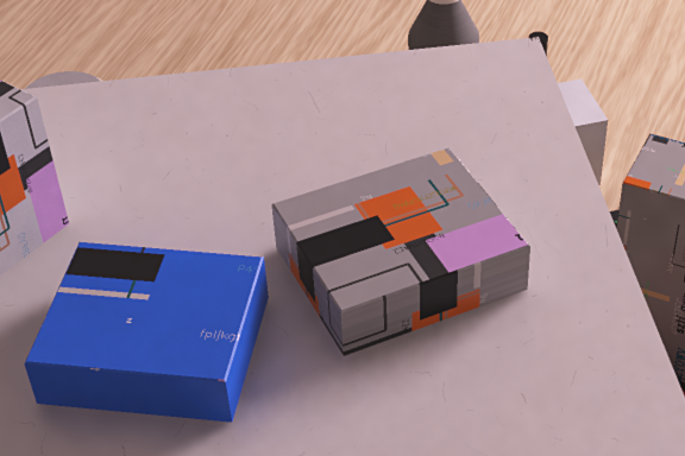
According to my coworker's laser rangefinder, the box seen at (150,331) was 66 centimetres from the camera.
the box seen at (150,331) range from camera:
66 centimetres
